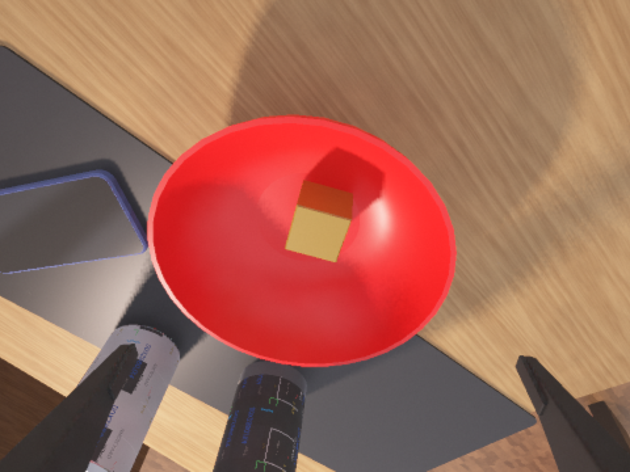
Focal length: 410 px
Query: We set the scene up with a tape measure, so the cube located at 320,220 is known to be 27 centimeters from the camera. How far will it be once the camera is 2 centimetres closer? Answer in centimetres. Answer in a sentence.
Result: That would be 25 centimetres.
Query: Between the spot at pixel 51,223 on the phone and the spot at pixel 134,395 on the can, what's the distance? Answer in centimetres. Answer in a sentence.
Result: It comes to 16 centimetres.
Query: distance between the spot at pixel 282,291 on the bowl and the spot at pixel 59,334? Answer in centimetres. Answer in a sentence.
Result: It comes to 26.6 centimetres.
